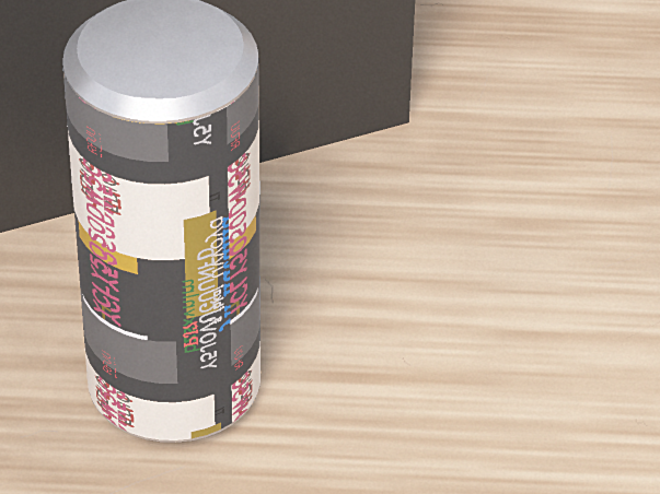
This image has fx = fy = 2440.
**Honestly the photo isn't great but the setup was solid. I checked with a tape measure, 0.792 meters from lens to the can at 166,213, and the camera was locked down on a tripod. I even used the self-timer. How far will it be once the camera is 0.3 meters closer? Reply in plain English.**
That comes to 0.492 meters.

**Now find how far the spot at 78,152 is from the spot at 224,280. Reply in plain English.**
The spot at 224,280 and the spot at 78,152 are 0.069 meters apart.

